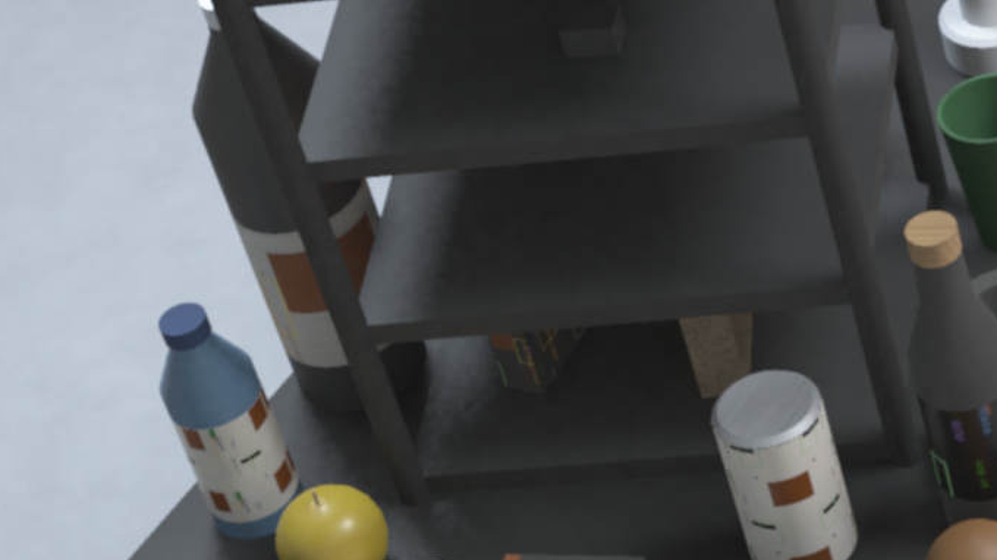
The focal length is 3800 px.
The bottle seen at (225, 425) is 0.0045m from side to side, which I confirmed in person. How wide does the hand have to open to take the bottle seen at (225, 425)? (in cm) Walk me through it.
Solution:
0.0045m can't be right, so I'll go by the picture.
Depth ≈ 236.3 cm
Edge pixels: (179, 437), (267, 400)
Size in the image = √((267 - 179)² + (437 - 400)²) = 95 px
True size = depth × size in the image / focal length = 236.3 × 95 / 3800 = 5.9 cm
